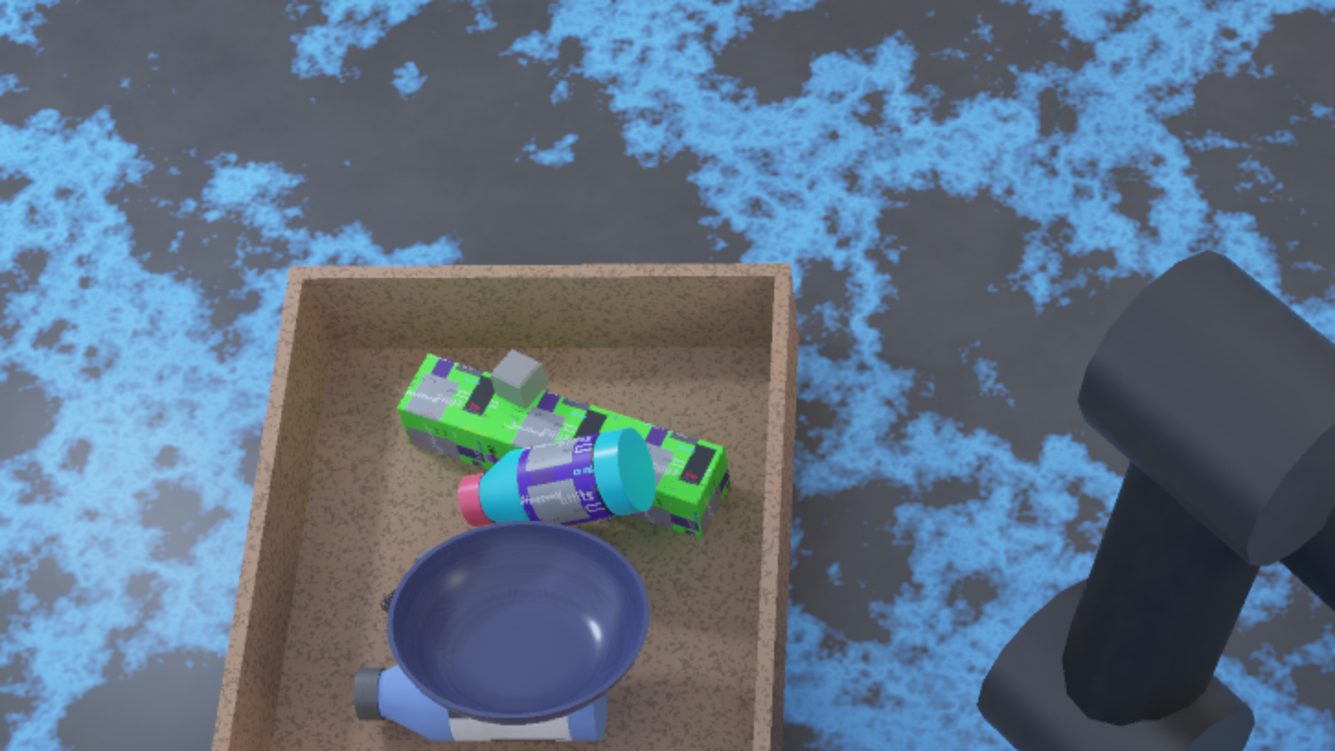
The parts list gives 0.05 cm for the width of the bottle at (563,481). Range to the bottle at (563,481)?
1.42 metres.

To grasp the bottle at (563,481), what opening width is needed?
Roughly 0.05 metres. The 0.05 cm figure must have the wrong number or unit.

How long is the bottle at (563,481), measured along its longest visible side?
0.11 metres.

